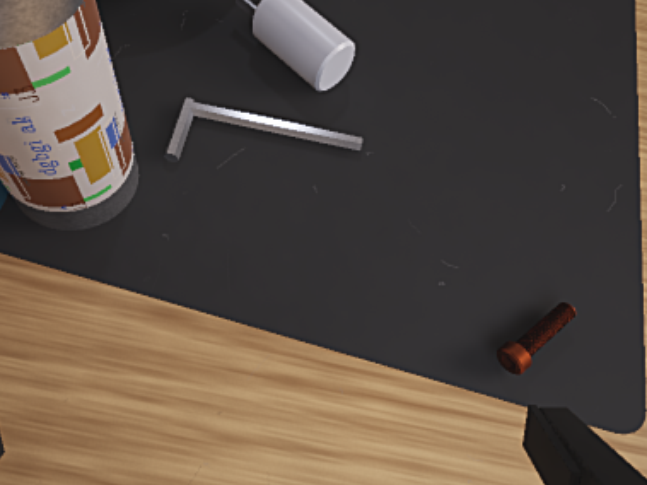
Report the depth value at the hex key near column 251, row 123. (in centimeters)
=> Along the camera's viewing axis, the hex key near column 251, row 123 is 25.2 centimetres out.
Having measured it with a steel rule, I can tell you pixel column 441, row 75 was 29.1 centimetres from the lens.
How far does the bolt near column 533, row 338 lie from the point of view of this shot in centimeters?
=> Relative to the camera, the bolt near column 533, row 338 sits at a depth of 21.9 centimetres.
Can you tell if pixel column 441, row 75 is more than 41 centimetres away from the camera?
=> no
